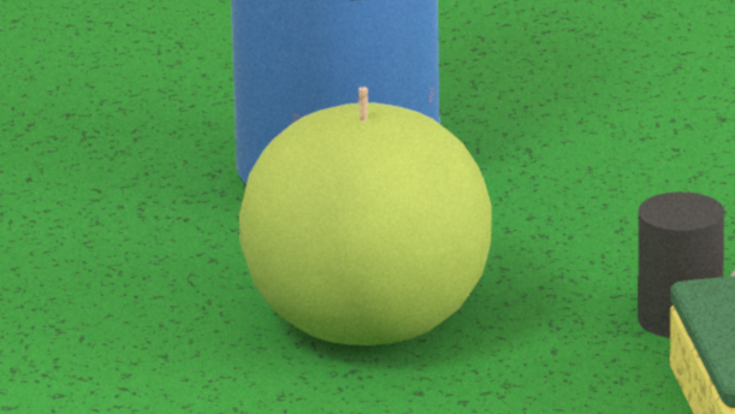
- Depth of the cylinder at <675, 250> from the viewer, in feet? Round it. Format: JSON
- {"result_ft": 5}
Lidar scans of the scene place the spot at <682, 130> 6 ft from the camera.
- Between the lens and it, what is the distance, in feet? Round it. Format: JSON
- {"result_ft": 6}
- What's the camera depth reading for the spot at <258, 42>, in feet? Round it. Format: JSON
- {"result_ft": 6}
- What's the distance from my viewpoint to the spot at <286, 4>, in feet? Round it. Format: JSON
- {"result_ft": 6}
